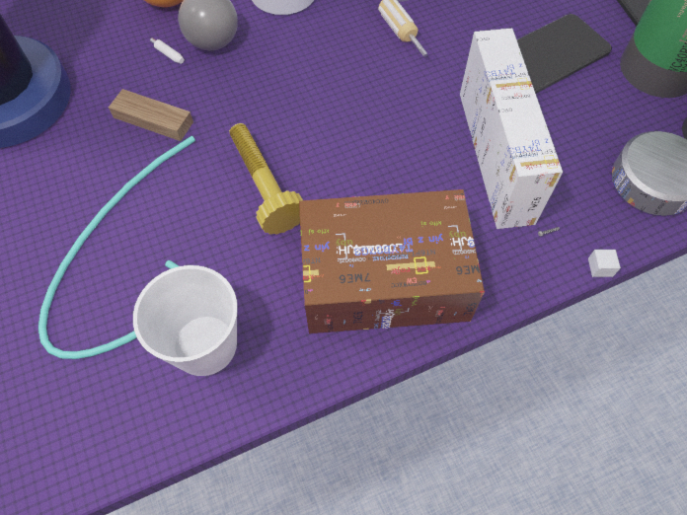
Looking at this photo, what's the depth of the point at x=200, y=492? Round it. That's 137 cm.
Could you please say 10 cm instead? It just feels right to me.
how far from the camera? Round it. It's roughly 137 cm from the lens.
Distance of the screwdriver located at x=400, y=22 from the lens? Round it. The camera is 72 cm from the screwdriver located at x=400, y=22.
